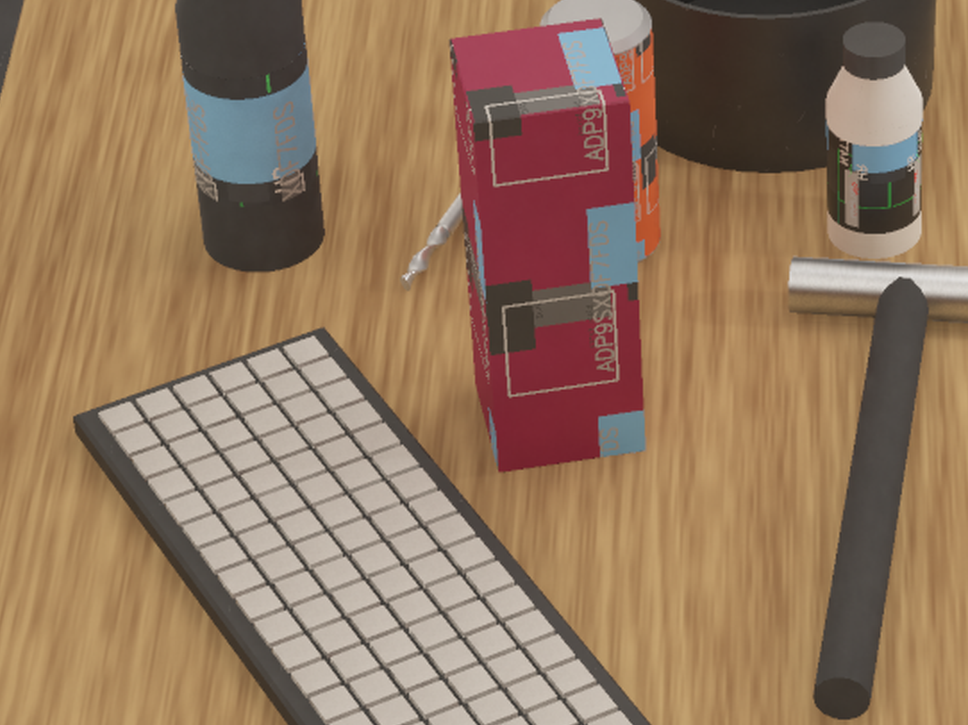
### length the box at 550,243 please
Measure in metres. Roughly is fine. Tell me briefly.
About 0.2 m, I think.

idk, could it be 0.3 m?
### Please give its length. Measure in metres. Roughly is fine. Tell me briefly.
Approximately 0.2 m.

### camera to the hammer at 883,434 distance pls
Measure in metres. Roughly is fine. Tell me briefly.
Close to 2 m.

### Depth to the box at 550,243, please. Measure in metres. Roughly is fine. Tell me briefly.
Maybe 2 m.

